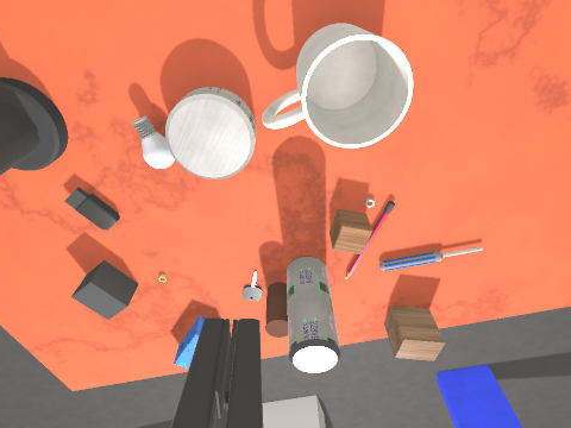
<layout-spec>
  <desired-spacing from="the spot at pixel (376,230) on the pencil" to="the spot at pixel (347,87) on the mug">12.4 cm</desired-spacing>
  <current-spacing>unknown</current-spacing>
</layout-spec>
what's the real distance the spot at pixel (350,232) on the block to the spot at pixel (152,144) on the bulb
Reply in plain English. Around 22.5 cm, point to point.
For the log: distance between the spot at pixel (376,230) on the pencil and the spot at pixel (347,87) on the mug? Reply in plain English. Estimated: 17.2 cm.
